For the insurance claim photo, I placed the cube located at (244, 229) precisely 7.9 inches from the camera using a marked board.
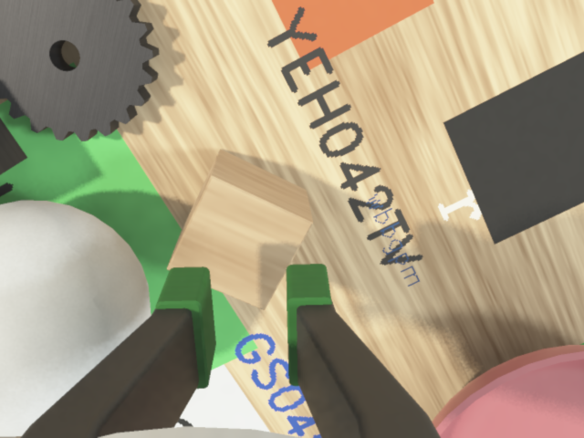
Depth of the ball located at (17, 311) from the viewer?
6.6 inches

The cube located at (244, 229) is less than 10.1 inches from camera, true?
yes

